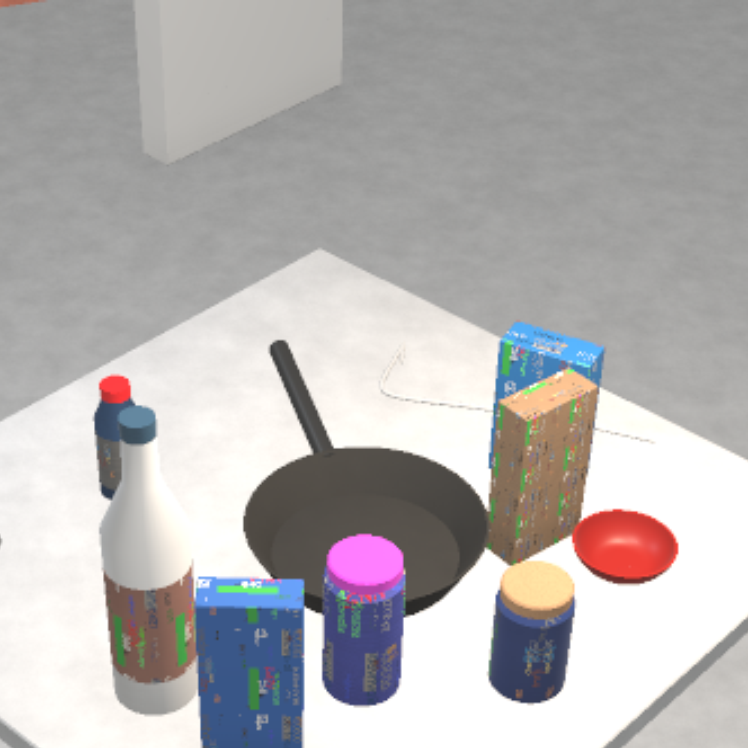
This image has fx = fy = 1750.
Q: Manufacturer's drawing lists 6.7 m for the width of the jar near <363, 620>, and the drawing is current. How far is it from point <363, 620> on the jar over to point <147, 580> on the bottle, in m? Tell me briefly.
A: Looks like 0.19 m.
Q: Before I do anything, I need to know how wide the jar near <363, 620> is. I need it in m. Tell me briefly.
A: About 0.07 m, going by the photo. Is 6.7 m a typo?
